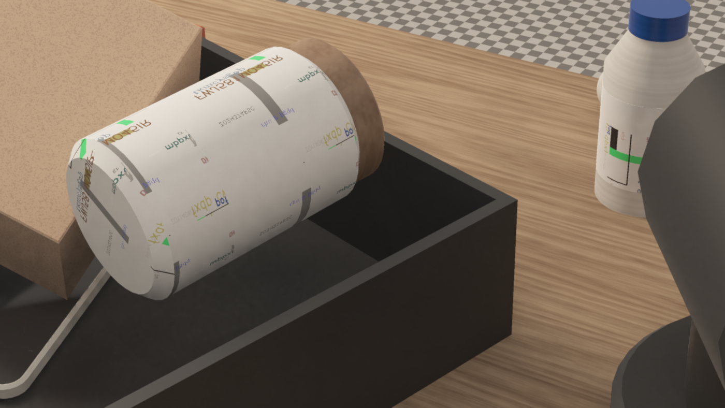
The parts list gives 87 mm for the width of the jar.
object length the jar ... 165 mm
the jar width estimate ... 87 mm
